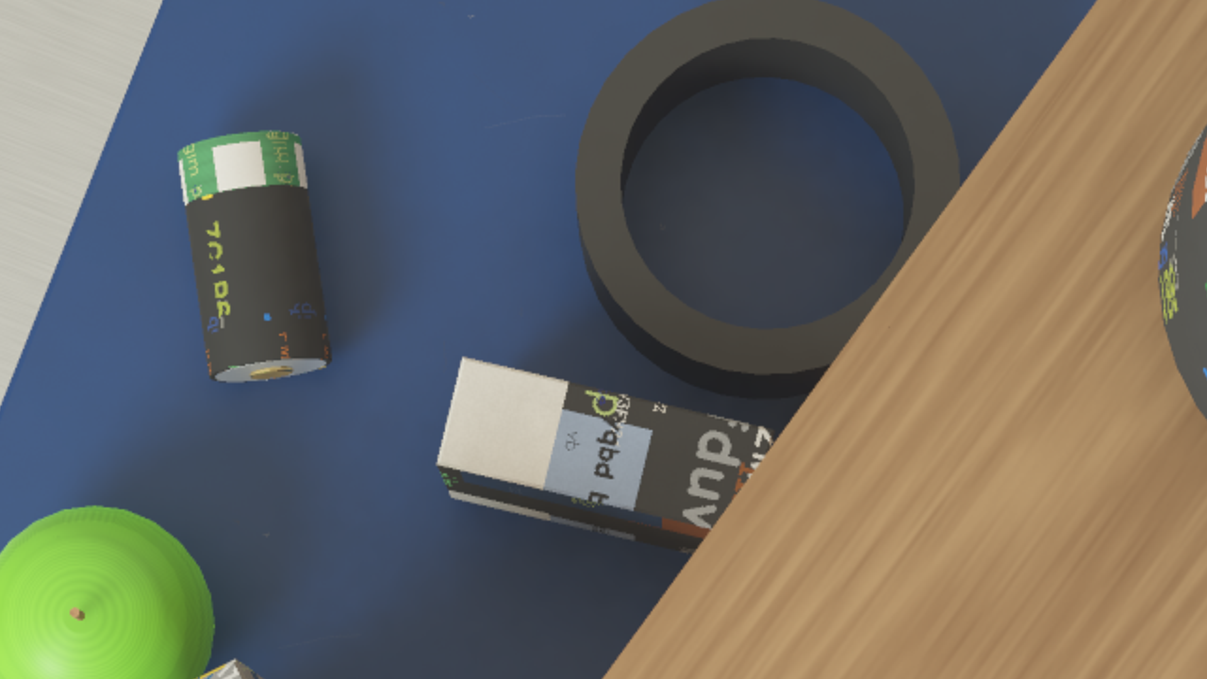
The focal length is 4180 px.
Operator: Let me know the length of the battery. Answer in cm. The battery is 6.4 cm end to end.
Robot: 6.4
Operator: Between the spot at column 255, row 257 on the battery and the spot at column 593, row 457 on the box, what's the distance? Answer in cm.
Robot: 11.5
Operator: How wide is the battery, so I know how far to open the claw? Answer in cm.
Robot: 3.3
